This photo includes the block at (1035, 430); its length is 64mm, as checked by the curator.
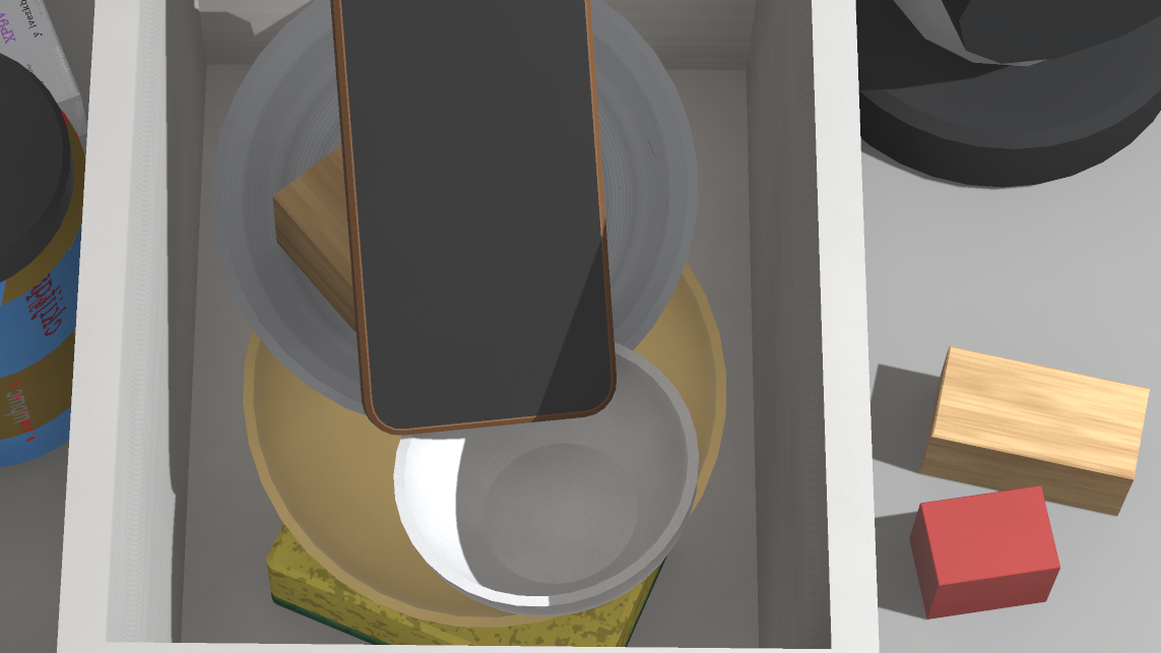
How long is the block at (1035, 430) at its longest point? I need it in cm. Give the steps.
True span = 6.4 cm (from the question)
No estimate is needed, so the answer is 6.4 cm.
